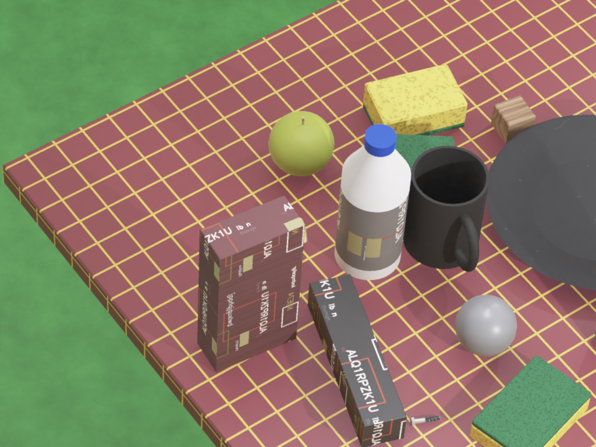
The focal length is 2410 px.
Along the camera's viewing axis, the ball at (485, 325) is 230 centimeters out.
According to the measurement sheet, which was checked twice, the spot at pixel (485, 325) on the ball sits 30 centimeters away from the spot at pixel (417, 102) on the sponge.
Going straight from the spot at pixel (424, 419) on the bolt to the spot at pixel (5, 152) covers 121 centimeters.
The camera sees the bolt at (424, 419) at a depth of 228 centimeters.
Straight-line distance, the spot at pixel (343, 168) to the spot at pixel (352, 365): 19 centimeters.
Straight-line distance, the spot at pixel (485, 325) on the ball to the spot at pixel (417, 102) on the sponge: 30 centimeters.
